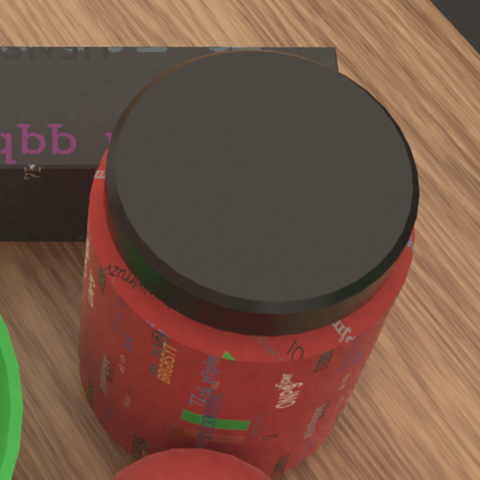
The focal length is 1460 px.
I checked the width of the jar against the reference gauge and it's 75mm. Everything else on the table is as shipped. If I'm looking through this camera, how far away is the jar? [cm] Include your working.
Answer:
Real size = 7.5 cm (your figure)
Endpoints: (86, 239), (404, 282)
Size in the image = sqrt((404 - 86)^2 + (282 - 239)^2) = 321 px
Depth = focal length * real size / size in the image = 1460 * 7.5 / 321 = 34.1 cm
